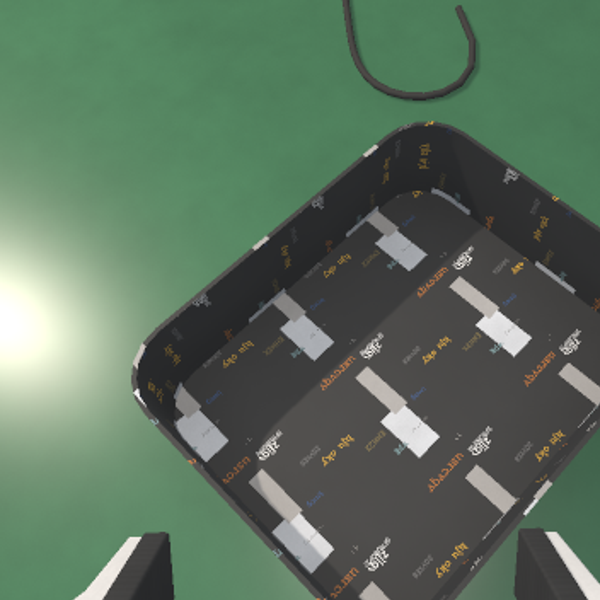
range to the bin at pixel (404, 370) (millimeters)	339
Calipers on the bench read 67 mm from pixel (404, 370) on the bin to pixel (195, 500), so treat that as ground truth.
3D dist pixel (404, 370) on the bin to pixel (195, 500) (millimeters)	67
